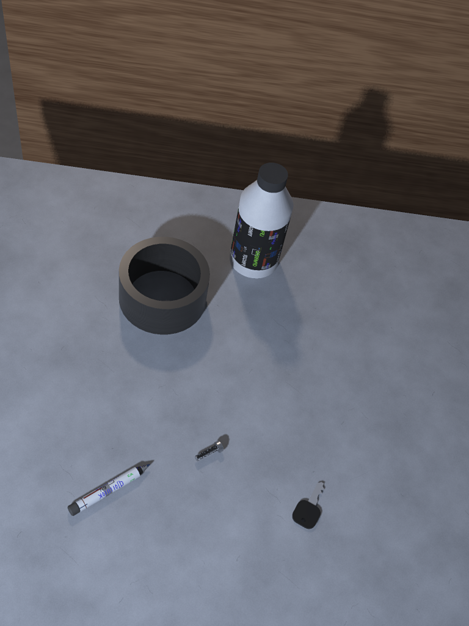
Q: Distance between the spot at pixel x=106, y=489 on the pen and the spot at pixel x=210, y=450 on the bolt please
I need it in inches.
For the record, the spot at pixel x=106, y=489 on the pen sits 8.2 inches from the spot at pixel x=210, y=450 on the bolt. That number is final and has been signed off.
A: 8.2
